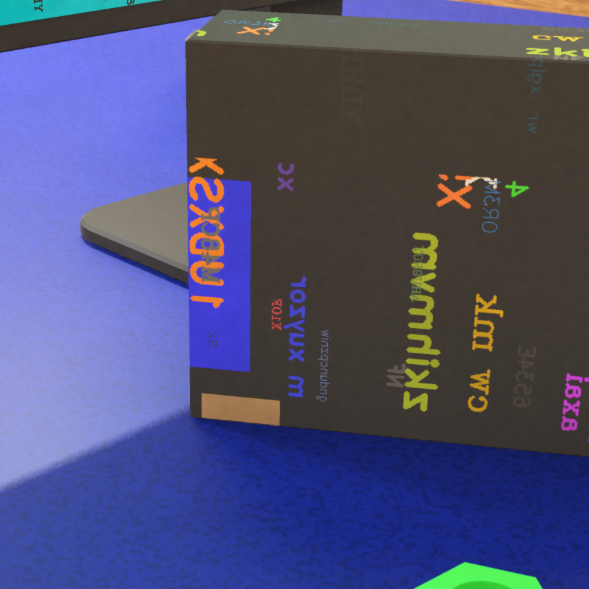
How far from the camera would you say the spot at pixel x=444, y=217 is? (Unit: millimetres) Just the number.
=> 489
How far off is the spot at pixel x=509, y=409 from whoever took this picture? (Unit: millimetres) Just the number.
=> 514
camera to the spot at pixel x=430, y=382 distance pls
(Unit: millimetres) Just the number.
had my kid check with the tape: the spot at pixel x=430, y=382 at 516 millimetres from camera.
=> 516
